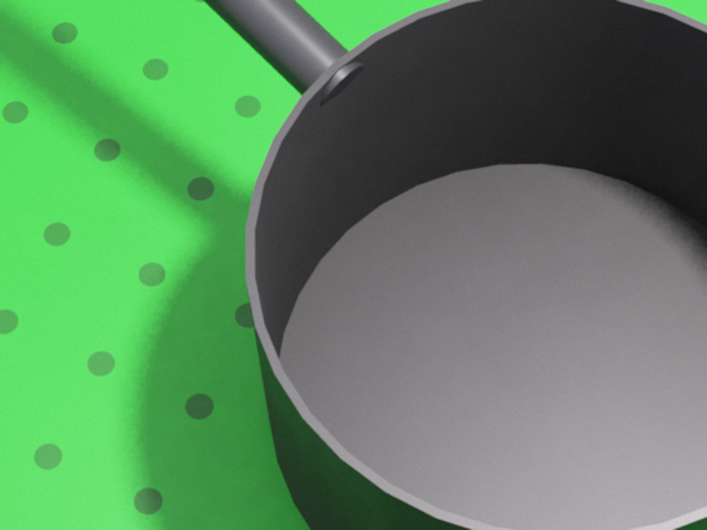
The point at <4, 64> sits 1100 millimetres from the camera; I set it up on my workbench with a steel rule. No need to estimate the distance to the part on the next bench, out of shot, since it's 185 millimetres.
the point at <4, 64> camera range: 1100 millimetres
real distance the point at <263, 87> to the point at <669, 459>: 277 millimetres
